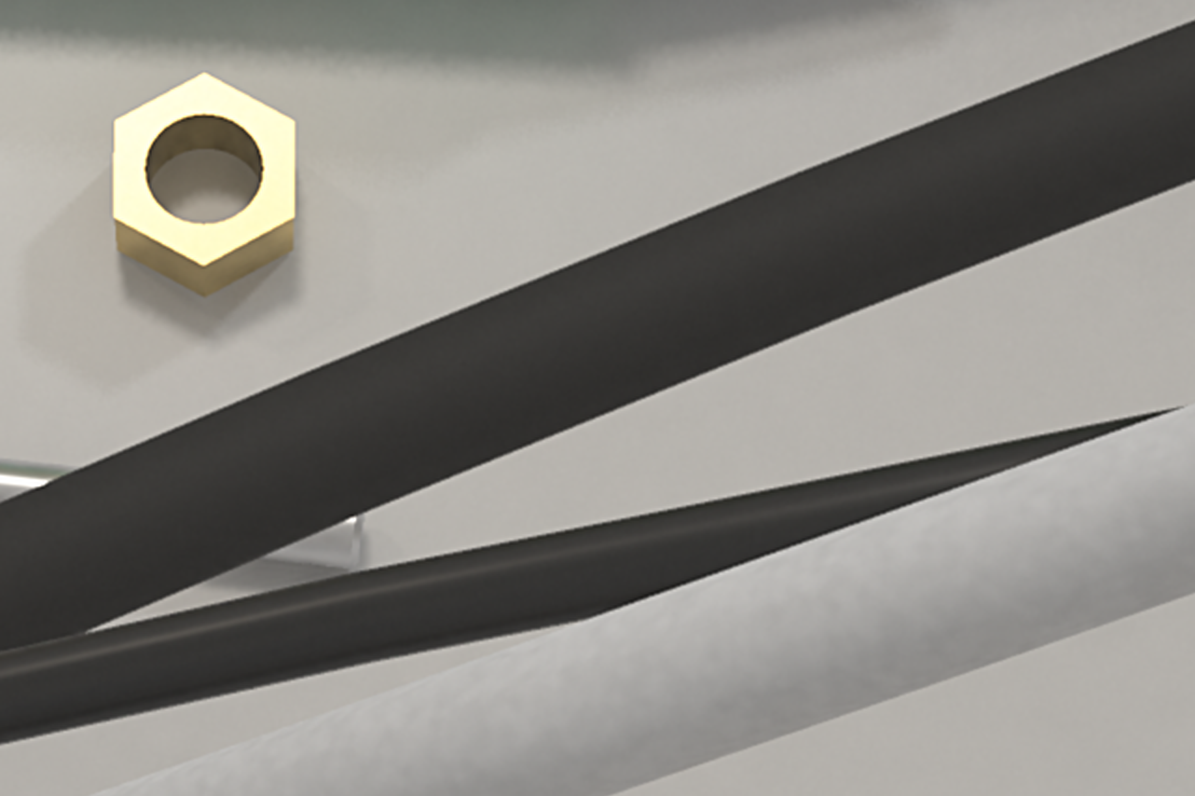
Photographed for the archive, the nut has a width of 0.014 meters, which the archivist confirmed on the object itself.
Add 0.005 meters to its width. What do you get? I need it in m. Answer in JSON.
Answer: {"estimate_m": 0.019}
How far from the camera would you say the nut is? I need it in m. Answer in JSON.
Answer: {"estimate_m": 0.669}
